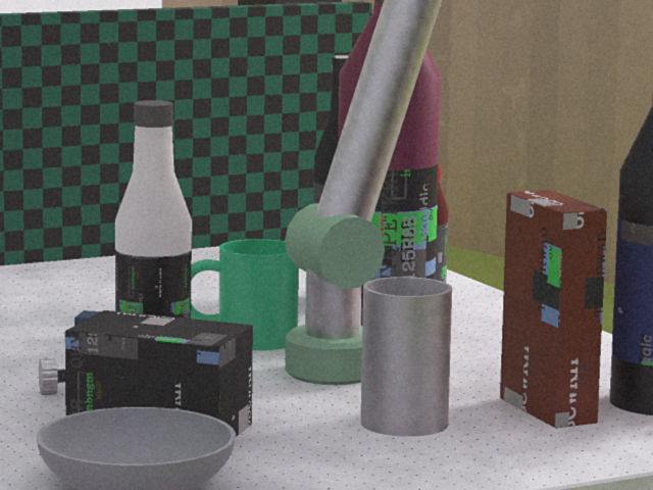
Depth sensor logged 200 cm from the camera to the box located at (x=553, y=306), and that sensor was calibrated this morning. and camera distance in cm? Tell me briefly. Depth: 200 centimetres.
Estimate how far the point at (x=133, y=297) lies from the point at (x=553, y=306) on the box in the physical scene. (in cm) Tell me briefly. It comes to 40 centimetres.
